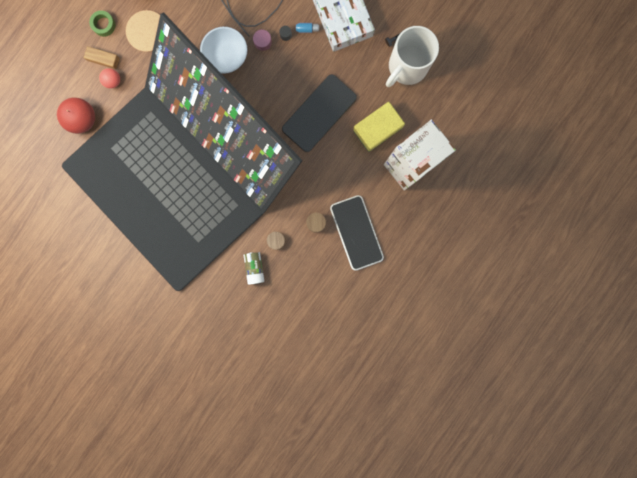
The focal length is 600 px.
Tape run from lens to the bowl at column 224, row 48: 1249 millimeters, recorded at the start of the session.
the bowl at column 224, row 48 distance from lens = 1249 millimeters
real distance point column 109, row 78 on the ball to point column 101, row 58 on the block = 54 millimeters
